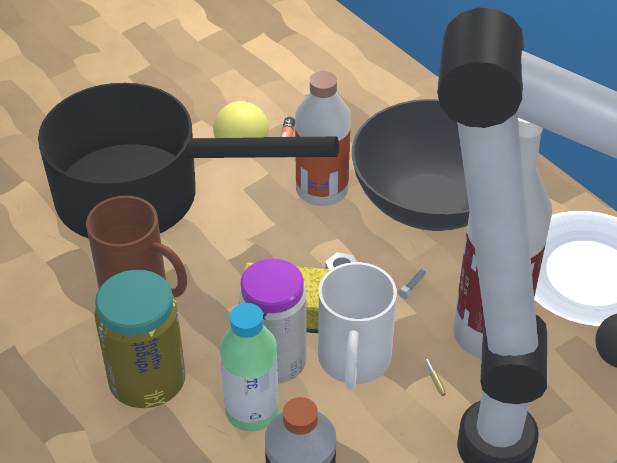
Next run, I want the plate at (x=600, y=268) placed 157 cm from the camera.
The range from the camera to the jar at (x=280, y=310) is 109 cm.
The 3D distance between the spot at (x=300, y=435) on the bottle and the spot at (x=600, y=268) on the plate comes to 45 cm.
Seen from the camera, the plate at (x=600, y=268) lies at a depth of 128 cm.
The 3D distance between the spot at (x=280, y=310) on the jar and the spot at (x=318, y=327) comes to 13 cm.
